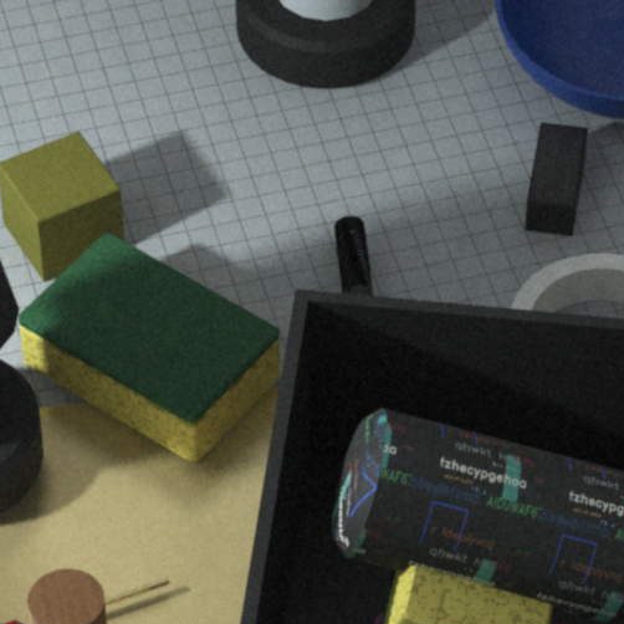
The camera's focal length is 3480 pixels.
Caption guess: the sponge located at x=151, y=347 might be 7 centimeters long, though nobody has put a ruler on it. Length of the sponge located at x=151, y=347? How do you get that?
Depth ≈ 171.2 cm
Opposite edges: (48, 286), (251, 405)
Apparent size = √((251 − 48)² + (405 − 286)²) = 235 px
Real size = depth × apparent size / focal length = 171.2 × 235 / 3480 = 11.6 cm
